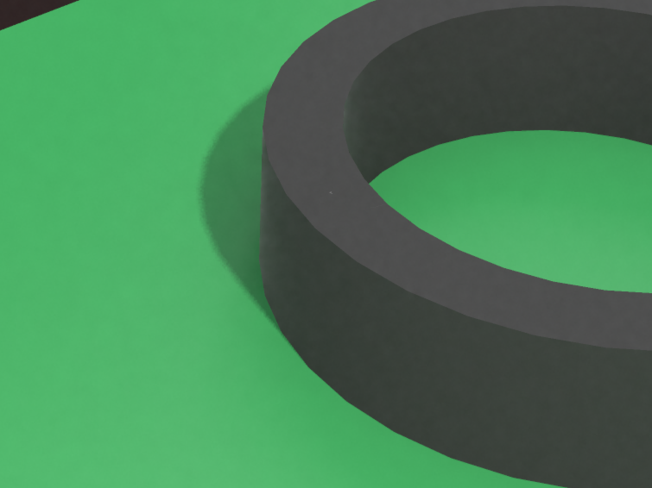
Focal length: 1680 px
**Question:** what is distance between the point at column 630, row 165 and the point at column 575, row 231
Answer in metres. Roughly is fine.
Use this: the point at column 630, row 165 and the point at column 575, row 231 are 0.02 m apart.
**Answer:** That's given as 0.02 m.

